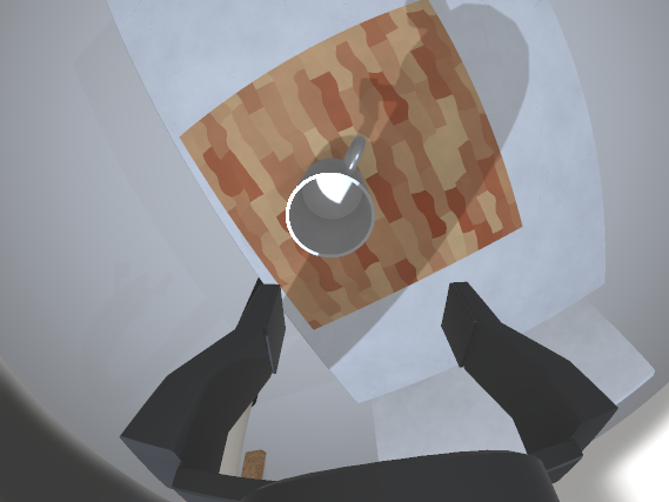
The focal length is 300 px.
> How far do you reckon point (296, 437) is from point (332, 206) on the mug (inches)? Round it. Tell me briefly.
~82 in
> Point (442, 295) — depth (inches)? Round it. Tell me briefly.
About 17 in.
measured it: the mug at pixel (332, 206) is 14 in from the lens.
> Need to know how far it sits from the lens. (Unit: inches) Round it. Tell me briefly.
14 in.
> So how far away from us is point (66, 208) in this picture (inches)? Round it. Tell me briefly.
44 in from the camera.
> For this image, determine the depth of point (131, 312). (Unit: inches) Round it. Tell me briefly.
The camera is 54 in from point (131, 312).
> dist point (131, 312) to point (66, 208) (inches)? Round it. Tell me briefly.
I get 26 in.
